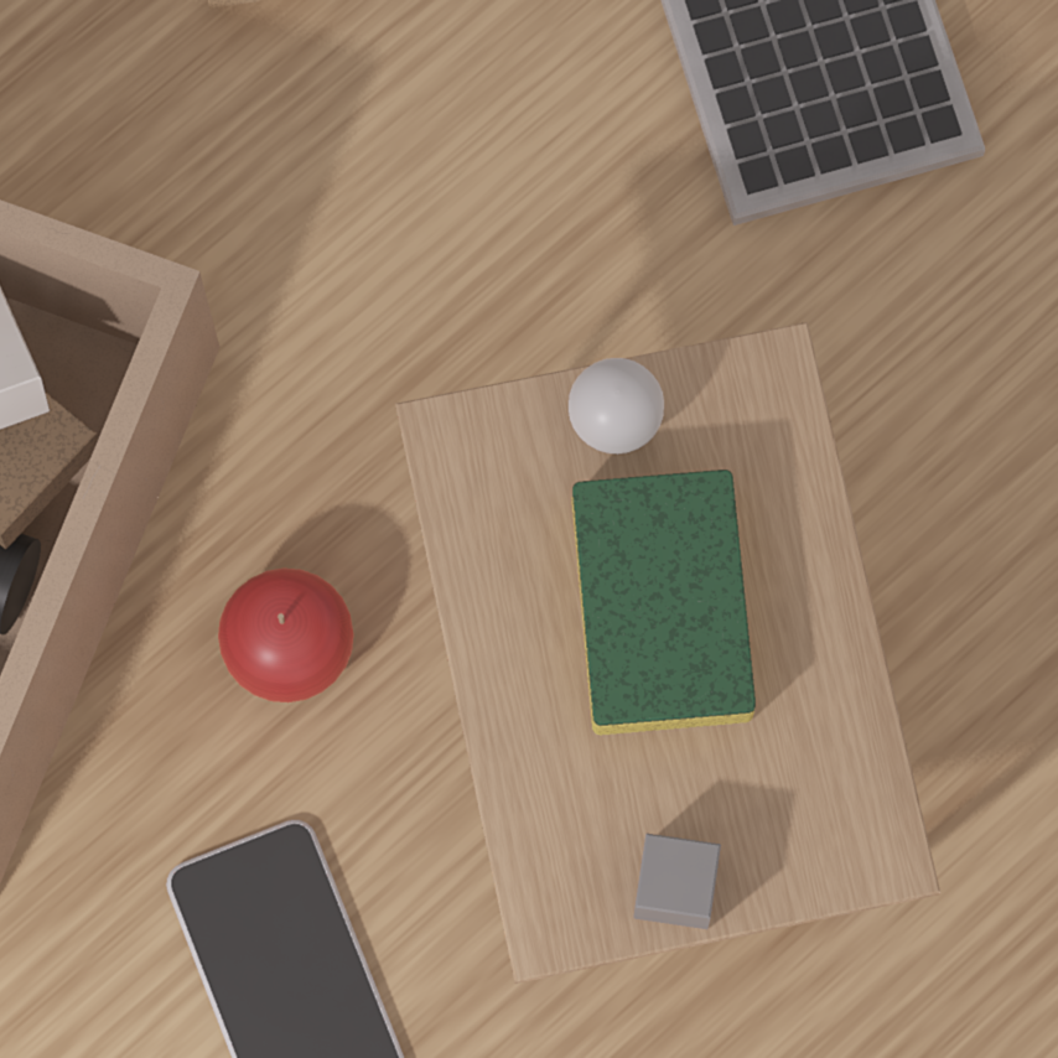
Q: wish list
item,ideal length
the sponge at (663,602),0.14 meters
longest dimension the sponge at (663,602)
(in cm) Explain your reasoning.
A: Distance ≈ 179.7 cm
Endpoints: (652, 476), (675, 727)
Apparent size = √((675 − 652)² + (727 − 476)²) = 252 px
Focal length ≈ 4080 px
Actual size = distance × apparent size ÷ focal length = 179.7 × 252 ÷ 4080 = 11.1 cm
